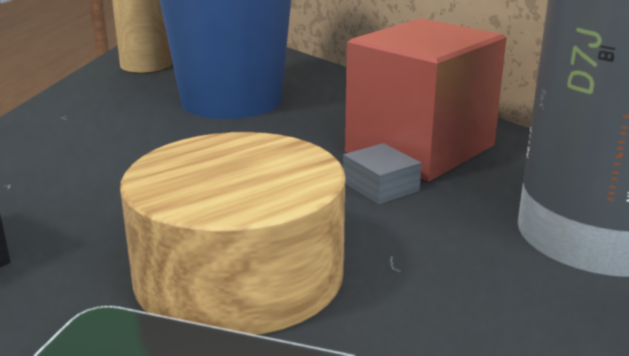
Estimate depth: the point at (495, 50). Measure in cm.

27.6 cm.

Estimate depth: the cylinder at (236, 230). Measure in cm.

17.4 cm.

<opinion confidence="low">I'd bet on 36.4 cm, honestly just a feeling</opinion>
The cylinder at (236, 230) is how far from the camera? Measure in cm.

17.4 cm.

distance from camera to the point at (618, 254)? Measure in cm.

21.1 cm.

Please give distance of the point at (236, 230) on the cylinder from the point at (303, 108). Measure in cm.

17.3 cm.

